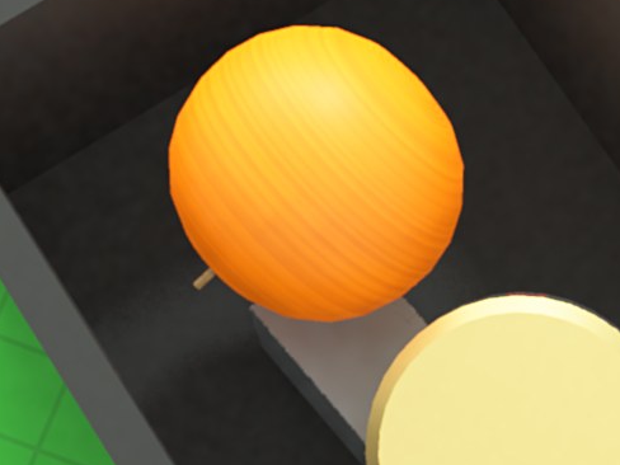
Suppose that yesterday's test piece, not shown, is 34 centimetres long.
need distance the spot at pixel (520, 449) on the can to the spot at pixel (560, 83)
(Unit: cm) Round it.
The vector from the spot at pixel (520, 449) on the can to the spot at pixel (560, 83) has a length of 17 centimetres.
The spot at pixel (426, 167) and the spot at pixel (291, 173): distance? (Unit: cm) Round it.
Going straight from the spot at pixel (426, 167) to the spot at pixel (291, 173) covers 4 centimetres.
